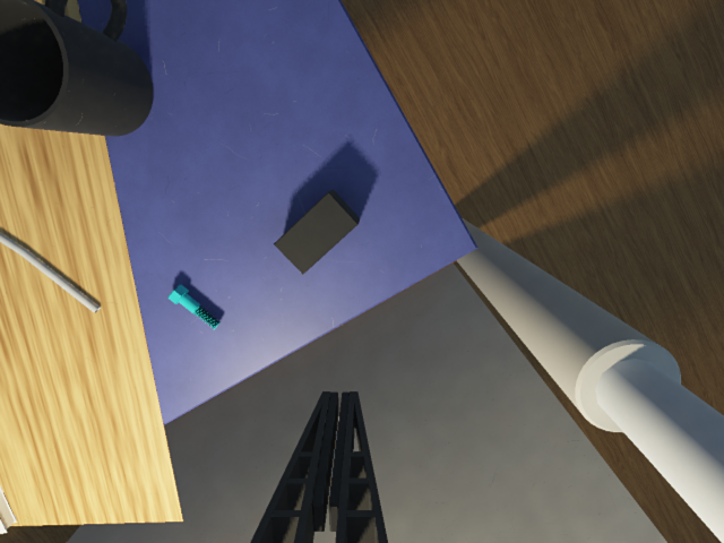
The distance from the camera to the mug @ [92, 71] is 27 centimeters.
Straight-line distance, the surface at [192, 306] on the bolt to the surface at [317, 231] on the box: 14 centimeters.
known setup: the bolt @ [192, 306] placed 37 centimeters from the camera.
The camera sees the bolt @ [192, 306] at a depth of 37 centimeters.
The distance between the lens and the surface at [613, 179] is 123 centimeters.
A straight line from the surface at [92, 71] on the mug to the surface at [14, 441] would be 38 centimeters long.
